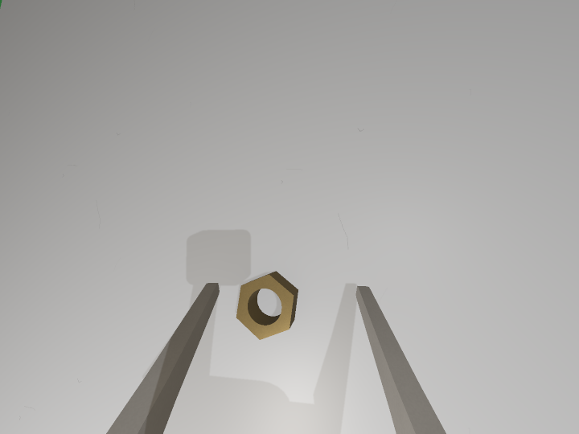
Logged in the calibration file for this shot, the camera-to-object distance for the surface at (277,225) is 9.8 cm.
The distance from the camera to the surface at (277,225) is 9.8 cm.
